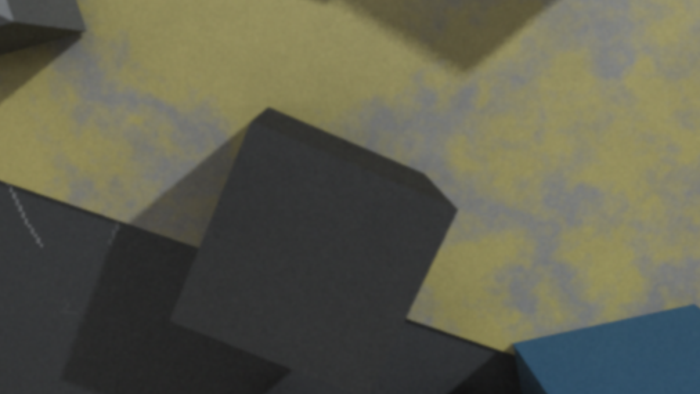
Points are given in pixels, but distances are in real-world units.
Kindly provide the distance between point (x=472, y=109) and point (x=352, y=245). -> approximately 4.5 cm
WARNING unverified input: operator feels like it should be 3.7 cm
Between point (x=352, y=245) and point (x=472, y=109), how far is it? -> approximately 4.5 cm
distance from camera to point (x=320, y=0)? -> approximately 12.6 cm
